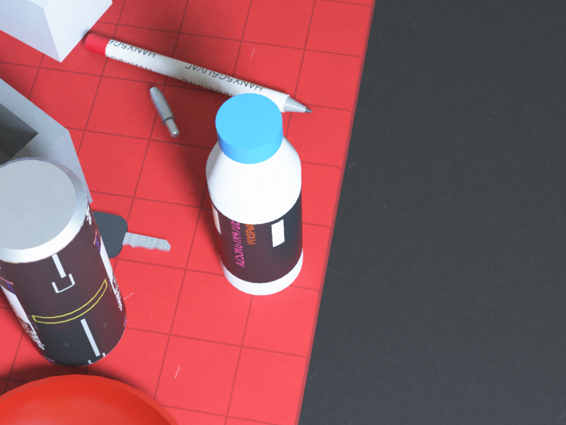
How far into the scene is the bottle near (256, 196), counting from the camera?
55.3 cm
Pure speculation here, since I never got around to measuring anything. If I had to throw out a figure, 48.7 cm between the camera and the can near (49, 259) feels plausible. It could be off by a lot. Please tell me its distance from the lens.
51.4 cm
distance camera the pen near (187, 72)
70.2 cm
